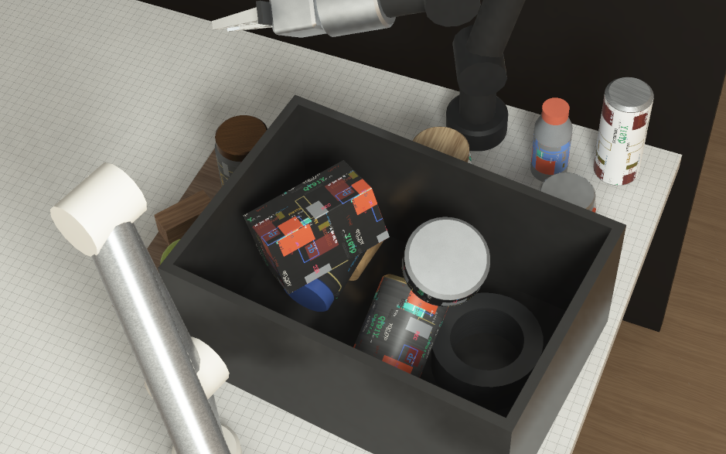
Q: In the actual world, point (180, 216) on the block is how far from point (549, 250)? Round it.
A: 42 centimeters
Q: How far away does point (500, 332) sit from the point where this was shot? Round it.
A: 143 centimeters
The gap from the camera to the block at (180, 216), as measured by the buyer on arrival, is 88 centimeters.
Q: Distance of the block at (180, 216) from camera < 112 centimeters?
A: yes
